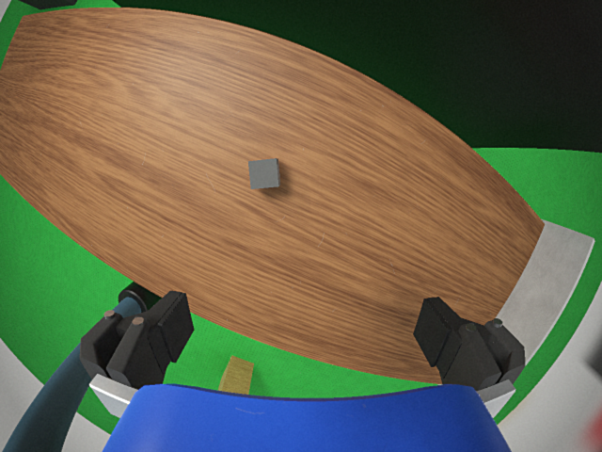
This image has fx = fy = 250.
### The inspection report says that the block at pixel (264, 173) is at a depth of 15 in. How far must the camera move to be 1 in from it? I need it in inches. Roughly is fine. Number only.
14

